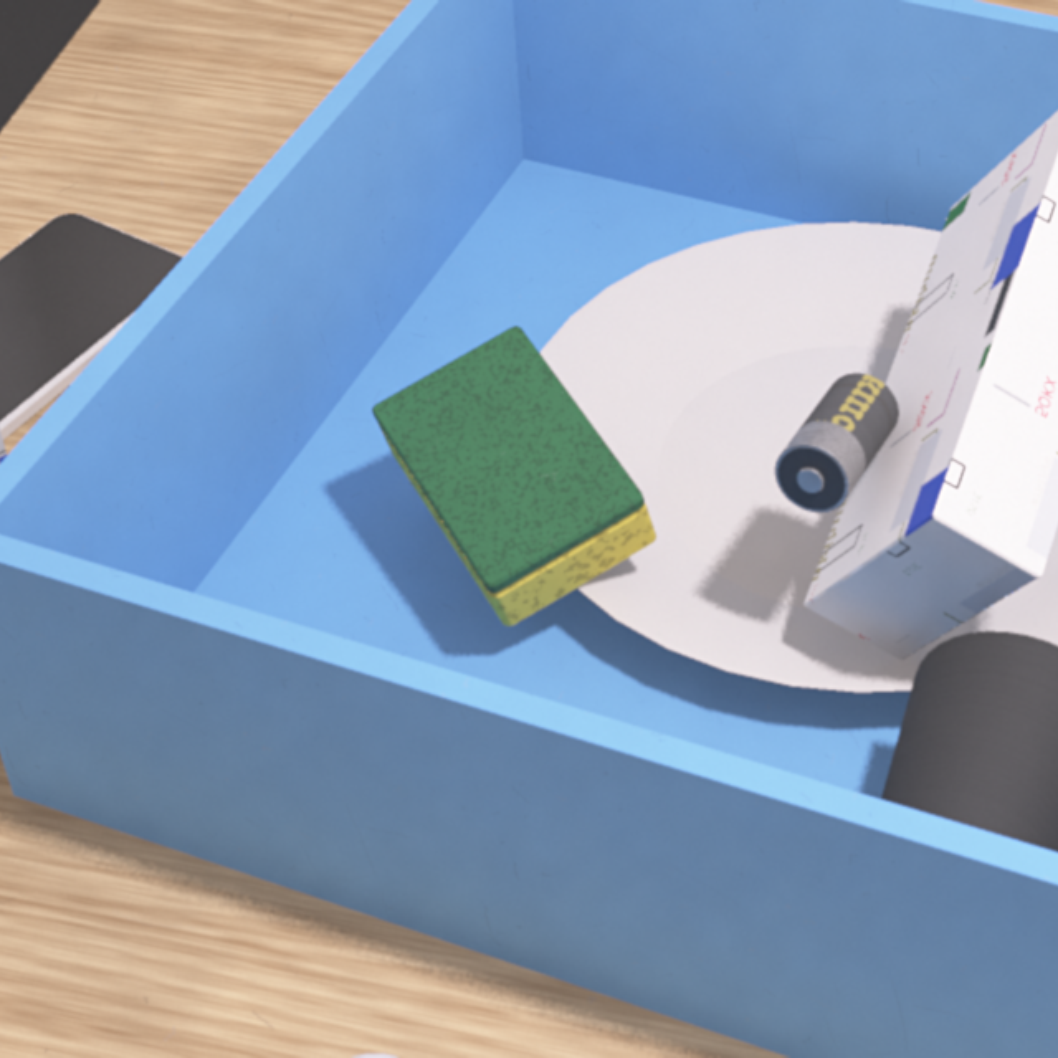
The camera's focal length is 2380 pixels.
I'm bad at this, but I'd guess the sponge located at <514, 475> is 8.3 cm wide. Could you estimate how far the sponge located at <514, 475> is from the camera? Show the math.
Physical span ≈ 6.3 cm
Opposite edges: (438, 522), (591, 423)
Apparent span = sqrt((591 - 438)^2 + (522 - 423)^2) = 182 px
Distance from the camera = focal length * physical span / apparent span = 2380 * 6.3 / 182 = 82.4 cm
